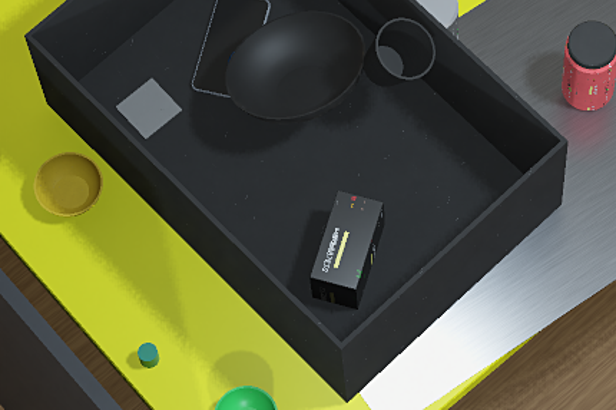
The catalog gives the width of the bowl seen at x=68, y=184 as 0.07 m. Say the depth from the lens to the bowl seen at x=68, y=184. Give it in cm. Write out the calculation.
Real size ≈ 7.0 cm (given)
Opposite edges: (35, 184), (102, 184)
Size in the image = 102 − 35 = 67 px
Focal length ≈ 2720 px
Depth = focal length × real size ÷ size in the image = 2720 × 7.0 ÷ 67 = 284.2 cm
